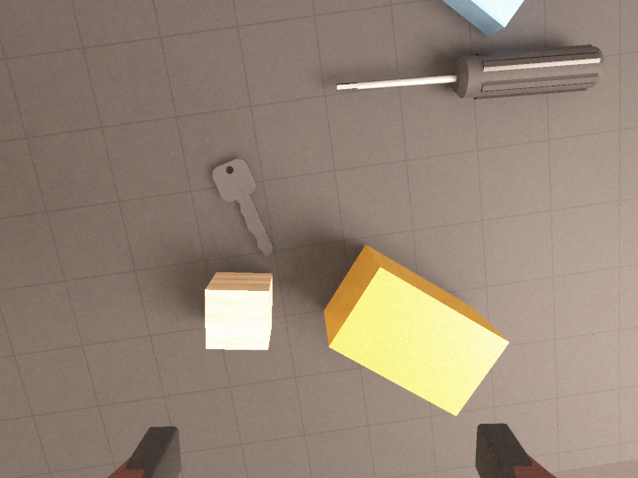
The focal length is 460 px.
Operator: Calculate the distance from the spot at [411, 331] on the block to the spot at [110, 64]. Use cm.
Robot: About 19.4 centimetres
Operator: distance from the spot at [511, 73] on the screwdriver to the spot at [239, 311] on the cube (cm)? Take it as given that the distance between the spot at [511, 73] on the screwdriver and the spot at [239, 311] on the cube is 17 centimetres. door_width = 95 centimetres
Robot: 17 centimetres
